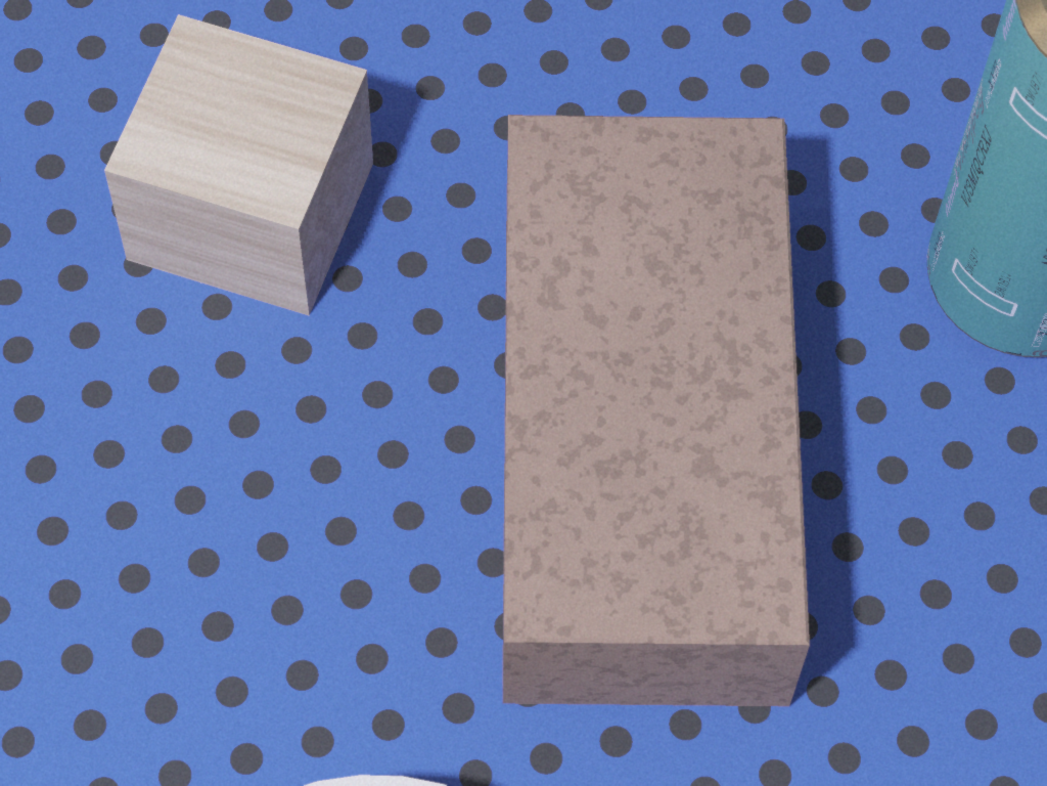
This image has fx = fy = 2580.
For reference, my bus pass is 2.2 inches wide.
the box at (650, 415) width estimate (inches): 3
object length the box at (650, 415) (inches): 6
